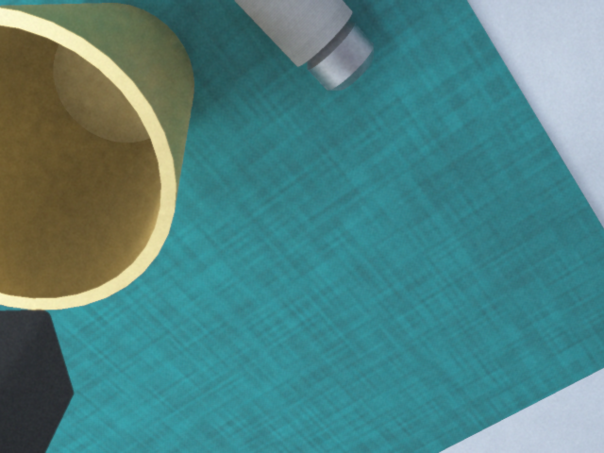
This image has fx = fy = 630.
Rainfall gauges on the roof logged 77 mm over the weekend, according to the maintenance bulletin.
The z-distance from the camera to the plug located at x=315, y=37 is 172 mm.
